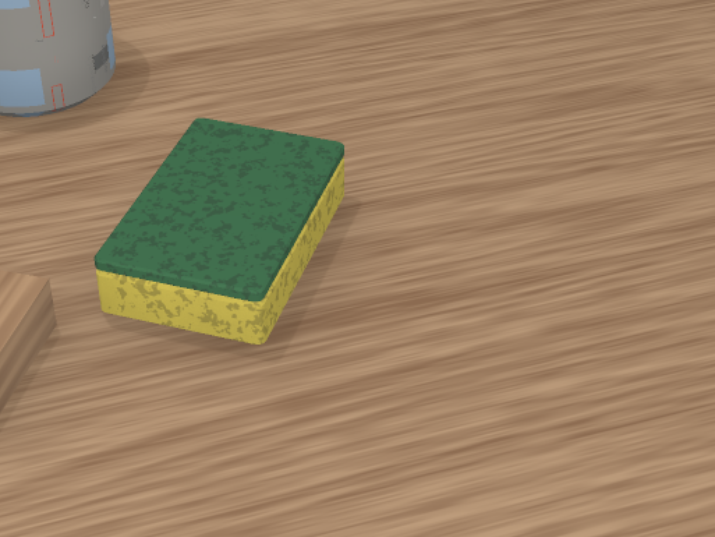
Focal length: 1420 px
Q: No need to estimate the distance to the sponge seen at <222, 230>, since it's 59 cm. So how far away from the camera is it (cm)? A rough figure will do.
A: 59 cm.
